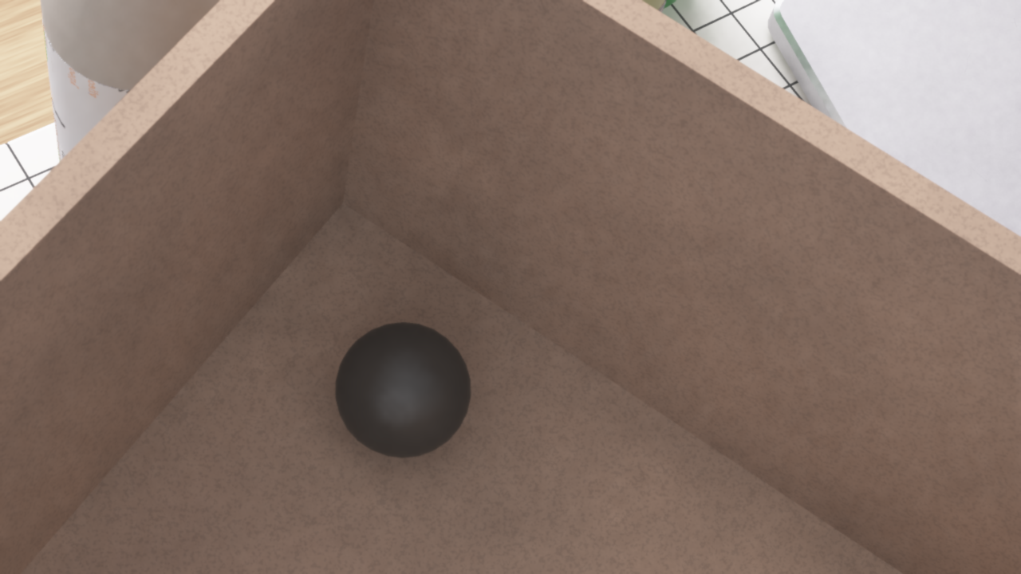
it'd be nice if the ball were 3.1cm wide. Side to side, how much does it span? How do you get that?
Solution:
Distance from the camera ≈ 54.6 cm
Endpoints: (335, 390), (470, 390)
Apparent span = 470 − 335 = 135 px
Focal length ≈ 1760 px
Physical span = distance from the camera × apparent span ÷ focal length = 54.6 × 135 ÷ 1760 = 4.2 cm
